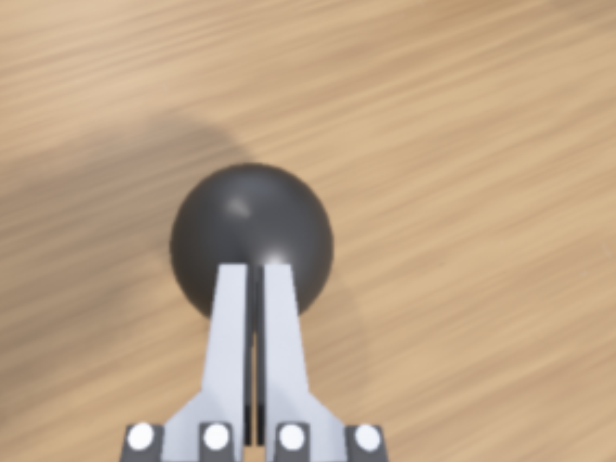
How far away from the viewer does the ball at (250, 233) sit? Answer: Around 6.7 in.
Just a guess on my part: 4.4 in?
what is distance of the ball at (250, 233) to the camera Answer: About 6.7 in.
